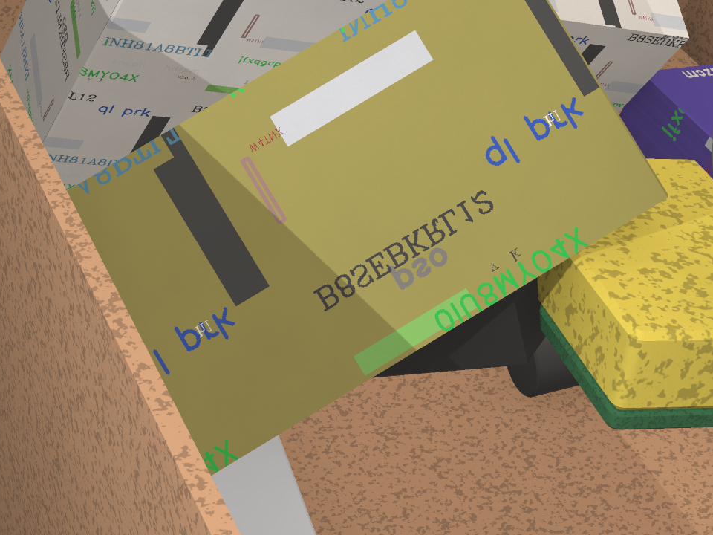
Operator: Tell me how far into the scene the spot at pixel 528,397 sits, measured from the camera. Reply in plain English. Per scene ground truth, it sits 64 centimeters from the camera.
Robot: That's 64 centimeters.
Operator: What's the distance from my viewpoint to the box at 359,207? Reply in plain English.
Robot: That's 49.8 centimeters.
